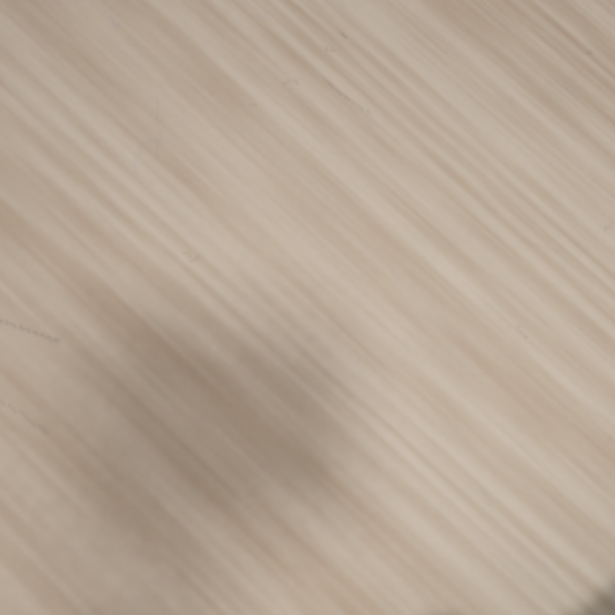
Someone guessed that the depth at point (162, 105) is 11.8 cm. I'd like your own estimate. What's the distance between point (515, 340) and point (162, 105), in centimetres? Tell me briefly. Estimated: 9.2 cm.
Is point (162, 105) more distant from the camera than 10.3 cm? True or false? true
